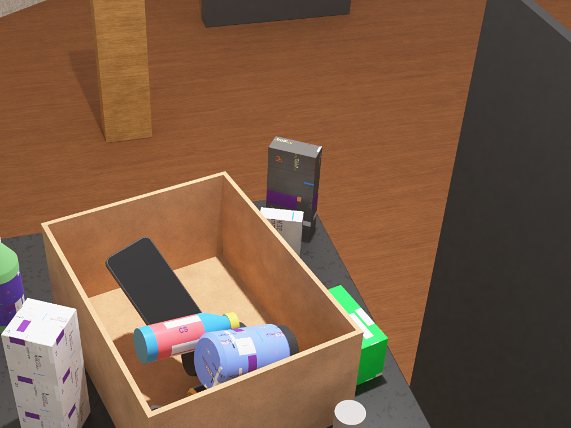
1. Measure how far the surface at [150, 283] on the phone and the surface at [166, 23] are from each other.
The distance is about 287.5 cm.
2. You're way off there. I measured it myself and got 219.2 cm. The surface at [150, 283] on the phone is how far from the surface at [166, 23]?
219.2 cm, going by the figure you gave.
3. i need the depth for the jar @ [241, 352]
That's 84.8 cm.
